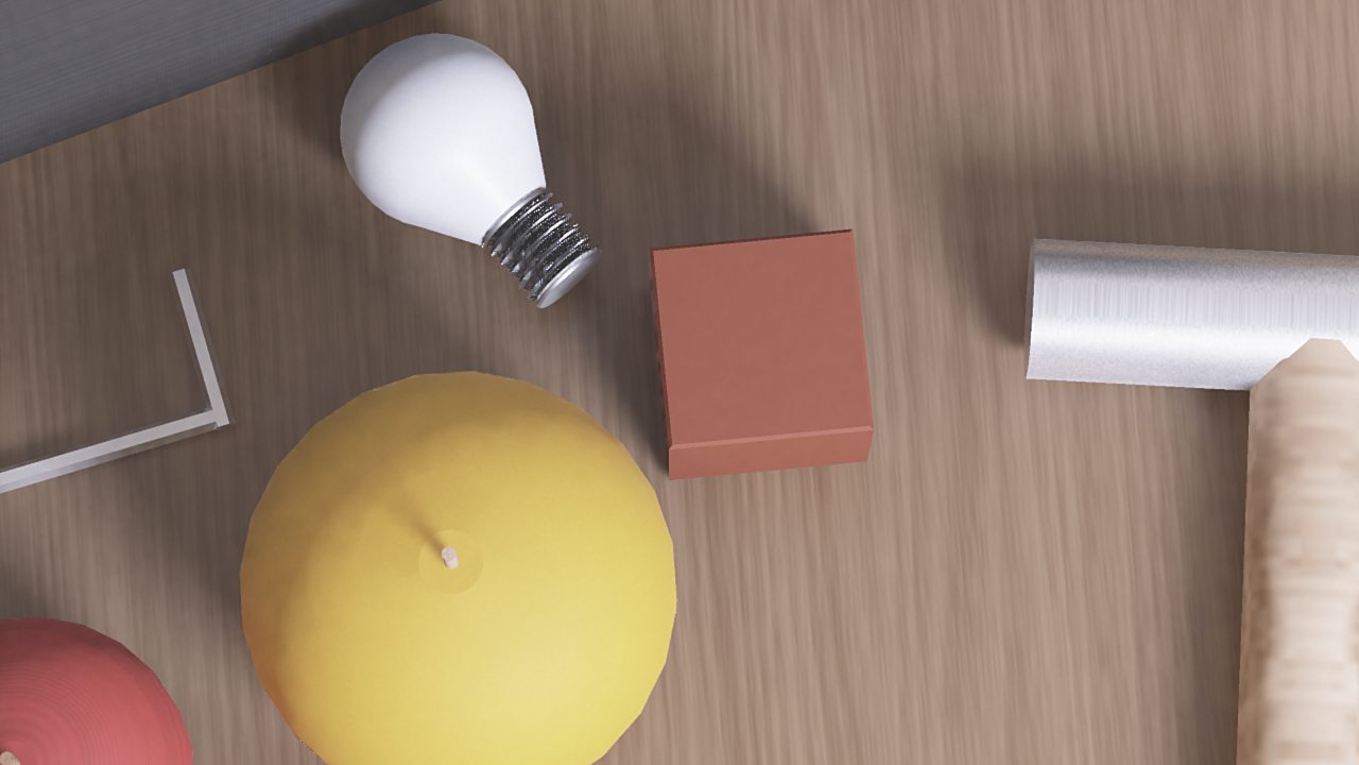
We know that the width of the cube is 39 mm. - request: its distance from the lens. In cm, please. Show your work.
True span ≈ 3.9 cm (as stated)
Opposite edges: (657, 364), (864, 344)
Span in pixels = √((864 − 657)² + (364 − 344)²) = 208 px
Focal length ≈ 5500 px
Distance = focal length × true span ÷ span in pixels = 5500 × 3.9 ÷ 208 = 103.1 cm
